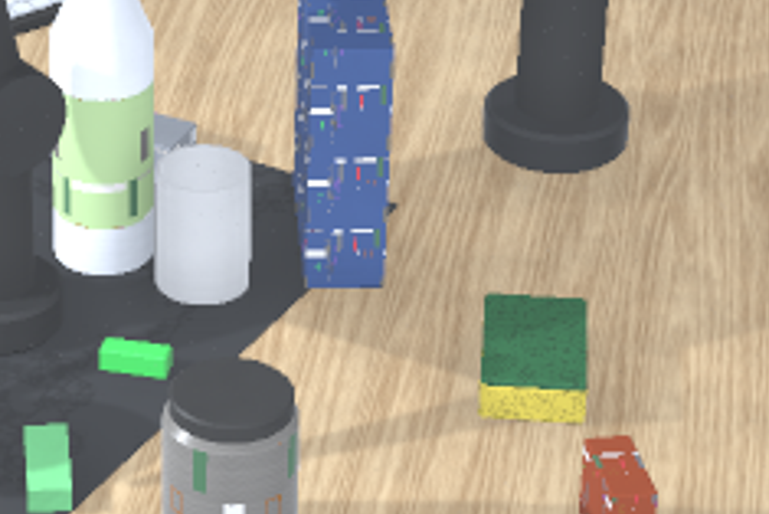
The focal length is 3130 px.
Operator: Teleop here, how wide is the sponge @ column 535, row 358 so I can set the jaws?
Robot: In reality, the sponge @ column 535, row 358 is 0.07 m wide.
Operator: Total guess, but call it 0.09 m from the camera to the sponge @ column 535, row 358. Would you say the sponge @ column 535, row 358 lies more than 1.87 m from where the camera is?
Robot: Yep.
